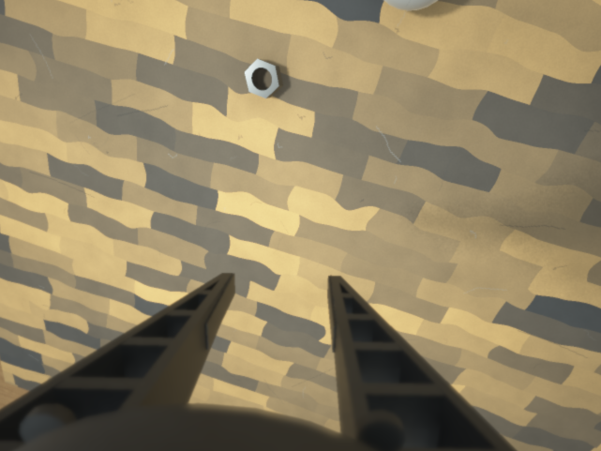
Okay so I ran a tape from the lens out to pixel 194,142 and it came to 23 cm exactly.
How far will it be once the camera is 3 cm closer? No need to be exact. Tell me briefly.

It works out to 20 cm.

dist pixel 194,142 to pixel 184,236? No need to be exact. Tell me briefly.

I get 8 cm.

